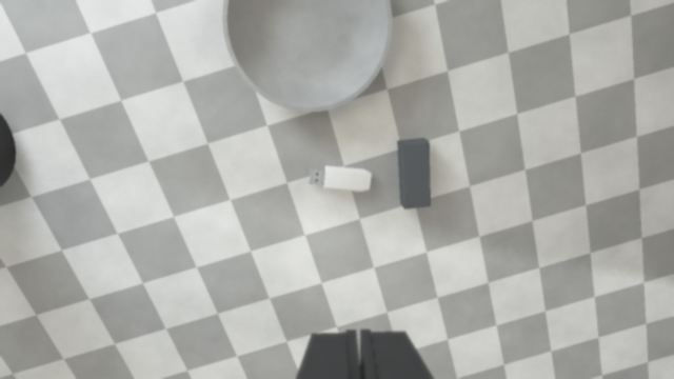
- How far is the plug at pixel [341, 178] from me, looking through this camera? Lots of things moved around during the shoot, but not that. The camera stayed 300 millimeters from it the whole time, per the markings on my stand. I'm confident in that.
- The camera is 300 millimeters from the plug at pixel [341, 178].
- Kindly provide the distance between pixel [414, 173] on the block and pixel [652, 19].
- It comes to 213 millimeters.
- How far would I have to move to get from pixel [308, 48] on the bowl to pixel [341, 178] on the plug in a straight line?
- I get 98 millimeters.
